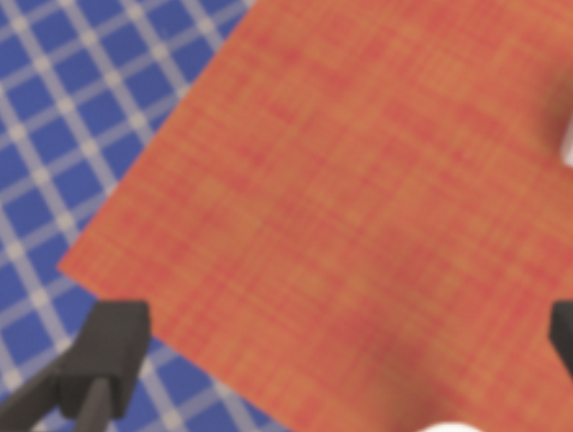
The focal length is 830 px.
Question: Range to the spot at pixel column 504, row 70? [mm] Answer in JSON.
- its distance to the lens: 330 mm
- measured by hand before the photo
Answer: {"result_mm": 330}

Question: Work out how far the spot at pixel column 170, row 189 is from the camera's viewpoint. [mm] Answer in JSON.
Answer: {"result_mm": 328}

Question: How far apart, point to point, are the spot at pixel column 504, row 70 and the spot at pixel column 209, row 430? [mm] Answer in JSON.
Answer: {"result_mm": 179}

